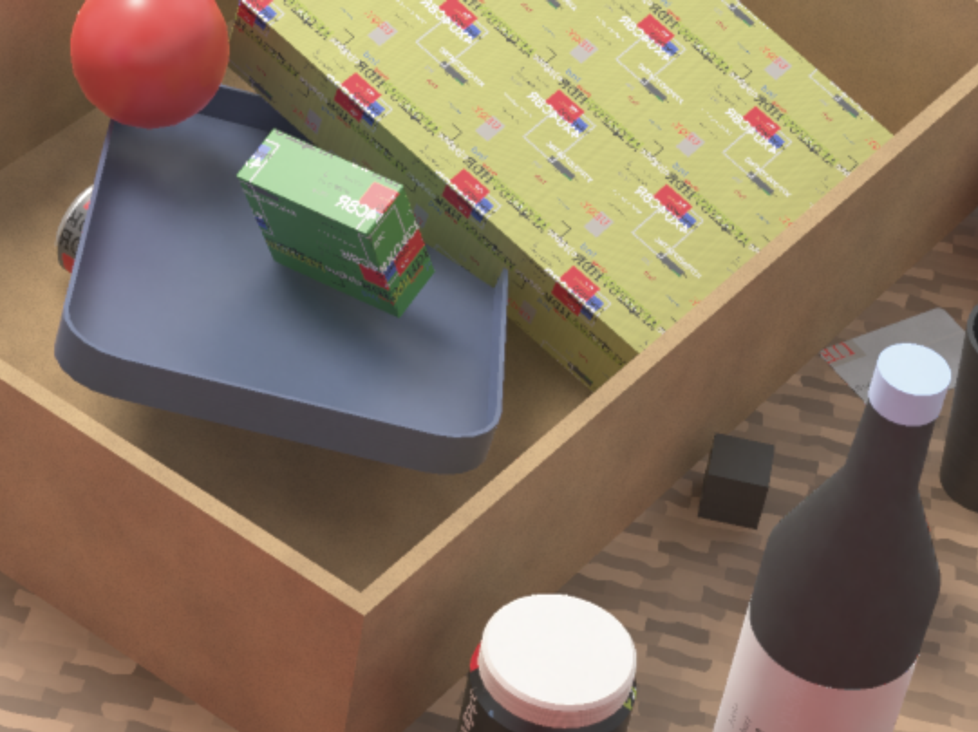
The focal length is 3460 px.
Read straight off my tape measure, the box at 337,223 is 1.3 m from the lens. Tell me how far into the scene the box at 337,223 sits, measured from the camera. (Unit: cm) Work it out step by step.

Distance from the camera ≈ 130.0 cm (as stated)
There's nothing to calculate: the depth is 130.0 cm.
